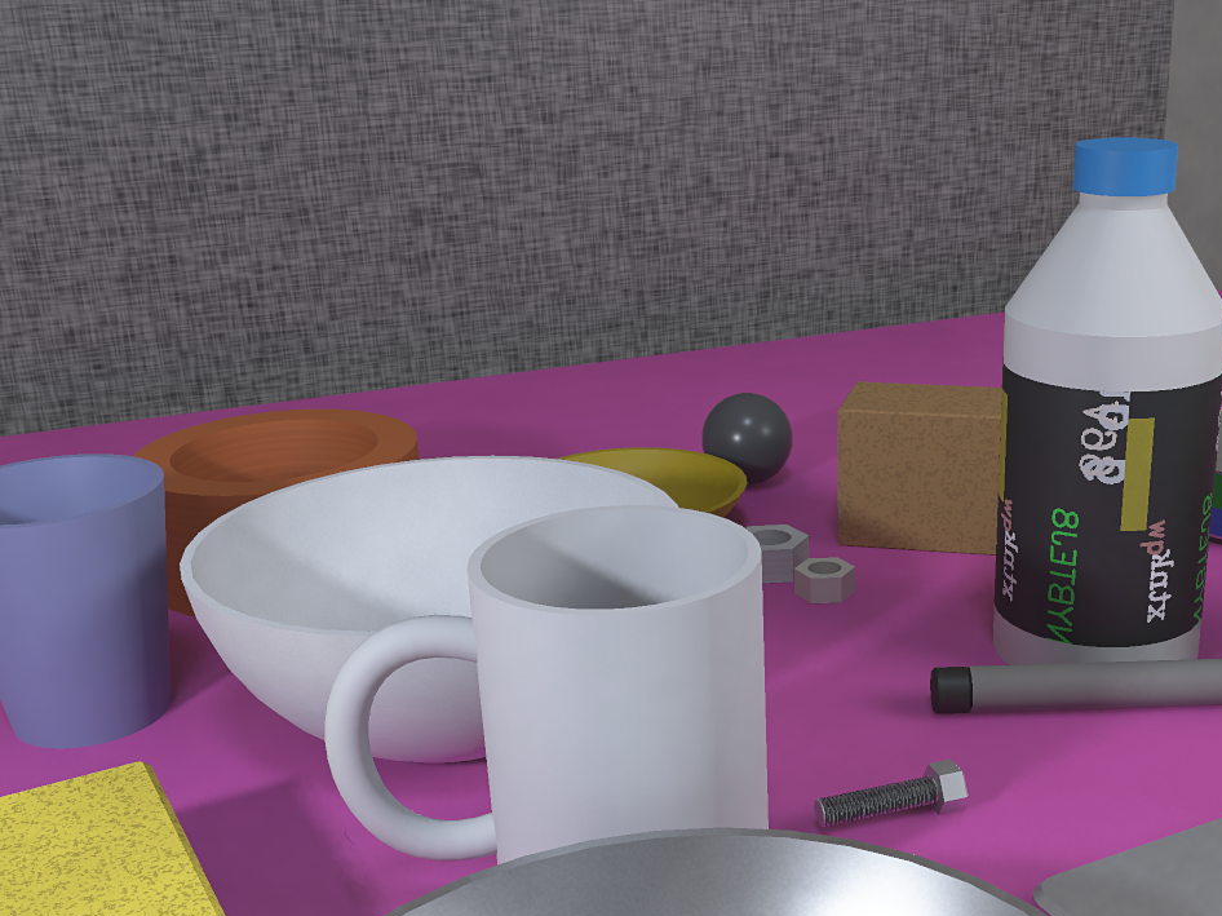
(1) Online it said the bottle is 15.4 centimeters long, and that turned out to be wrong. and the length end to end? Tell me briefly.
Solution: Along its longest axis, the bottle measures 16 centimeters.
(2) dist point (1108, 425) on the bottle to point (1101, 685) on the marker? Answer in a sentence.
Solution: Taking depth into account, point (1108, 425) on the bottle and point (1101, 685) on the marker are 7.9 centimeters apart.
